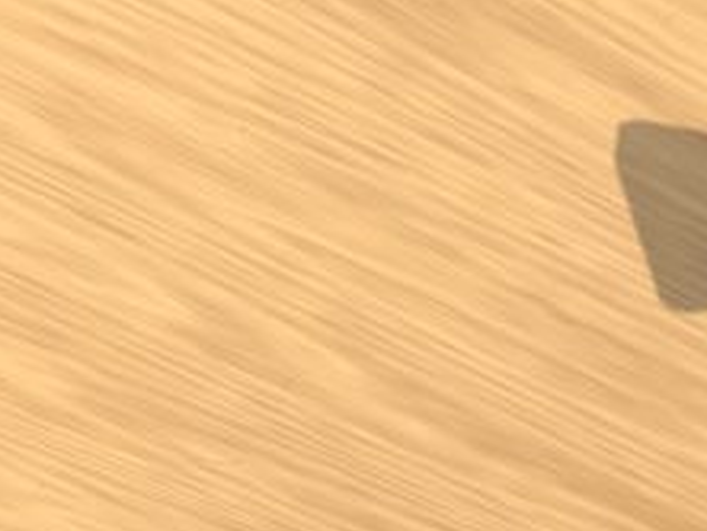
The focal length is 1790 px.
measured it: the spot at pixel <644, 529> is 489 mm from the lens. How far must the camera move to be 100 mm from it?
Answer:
That comes to 389 mm.
